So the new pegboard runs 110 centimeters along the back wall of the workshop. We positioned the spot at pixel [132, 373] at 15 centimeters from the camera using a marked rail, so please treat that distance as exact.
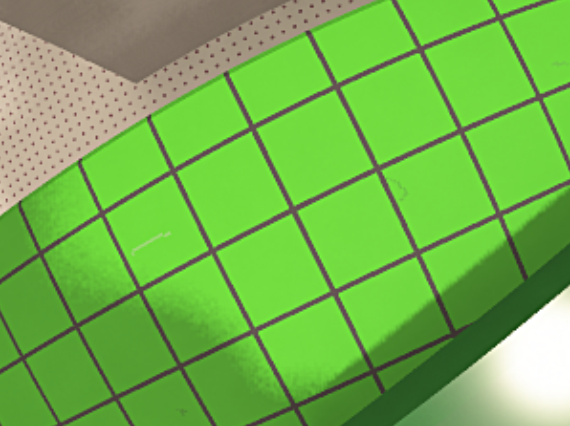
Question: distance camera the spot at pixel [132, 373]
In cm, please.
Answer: 15

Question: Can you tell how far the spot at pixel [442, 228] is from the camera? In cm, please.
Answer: 13.8

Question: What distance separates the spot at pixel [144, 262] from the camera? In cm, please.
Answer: 14.8

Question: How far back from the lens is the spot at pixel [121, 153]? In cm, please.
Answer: 14.8

